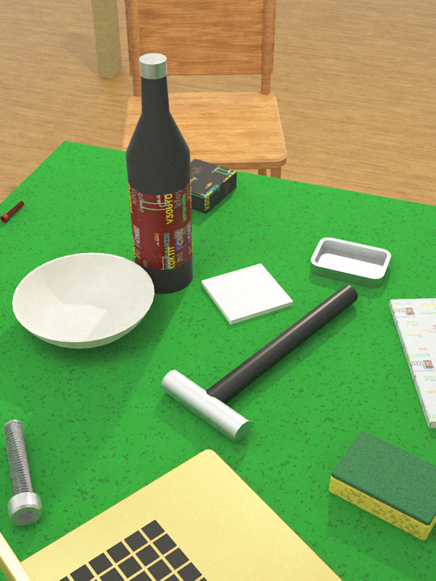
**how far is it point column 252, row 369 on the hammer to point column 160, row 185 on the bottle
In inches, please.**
9.4 inches

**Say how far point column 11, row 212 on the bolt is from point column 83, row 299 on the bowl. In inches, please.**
9.2 inches

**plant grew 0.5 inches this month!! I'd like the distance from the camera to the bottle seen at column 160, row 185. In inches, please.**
36.8 inches

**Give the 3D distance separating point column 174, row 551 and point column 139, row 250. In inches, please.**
15.9 inches

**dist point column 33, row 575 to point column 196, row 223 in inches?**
23 inches

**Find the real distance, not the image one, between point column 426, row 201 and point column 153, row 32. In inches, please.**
44.2 inches

